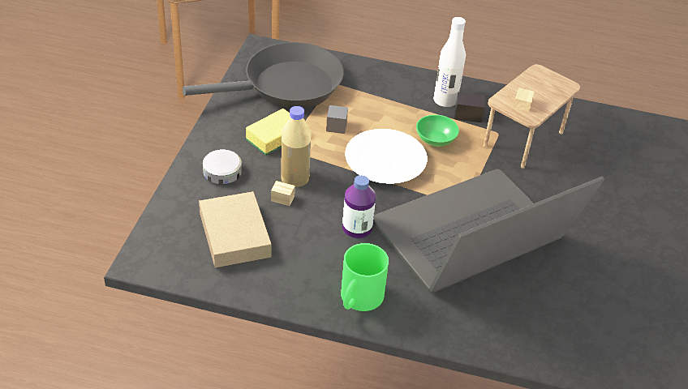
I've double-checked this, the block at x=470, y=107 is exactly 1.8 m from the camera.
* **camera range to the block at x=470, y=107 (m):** 1.8
